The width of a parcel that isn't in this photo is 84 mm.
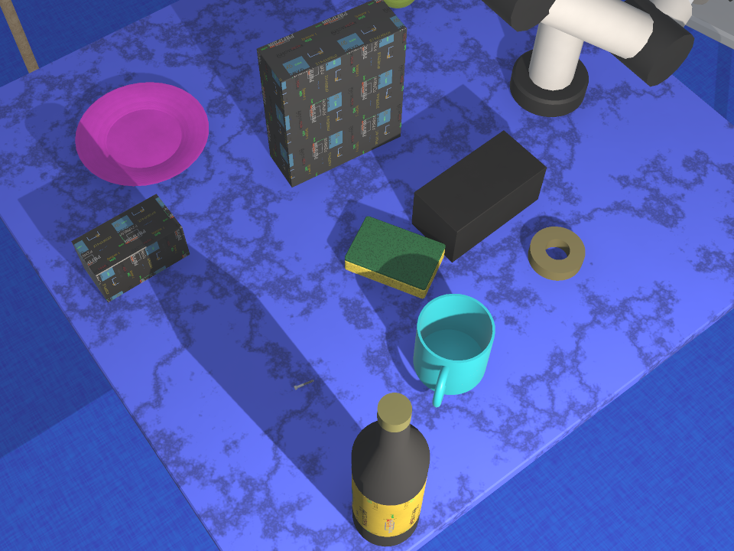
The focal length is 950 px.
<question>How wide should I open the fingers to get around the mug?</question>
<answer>87 mm</answer>
